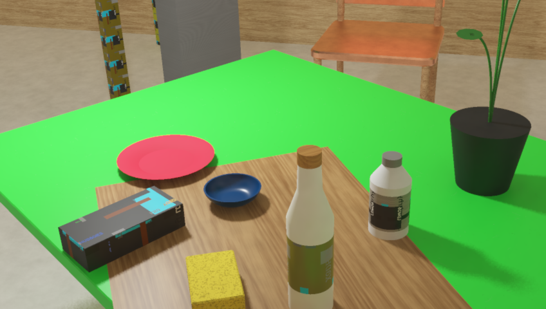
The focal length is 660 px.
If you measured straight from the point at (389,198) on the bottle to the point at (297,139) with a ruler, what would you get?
Going straight from the point at (389,198) on the bottle to the point at (297,139) covers 39.1 cm.
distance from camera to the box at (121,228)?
Seen from the camera, the box at (121,228) lies at a depth of 99.1 cm.
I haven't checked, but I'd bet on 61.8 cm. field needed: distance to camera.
The depth of the box at (121,228) is 99.1 cm.
